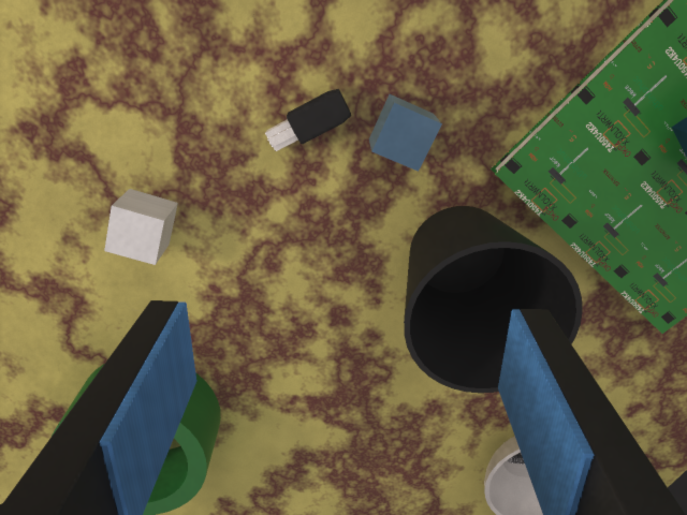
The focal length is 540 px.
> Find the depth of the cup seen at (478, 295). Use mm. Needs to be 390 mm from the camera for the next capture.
342
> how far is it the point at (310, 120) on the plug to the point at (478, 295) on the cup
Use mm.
151
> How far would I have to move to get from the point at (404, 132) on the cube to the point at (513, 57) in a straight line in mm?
75
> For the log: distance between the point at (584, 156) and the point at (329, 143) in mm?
144
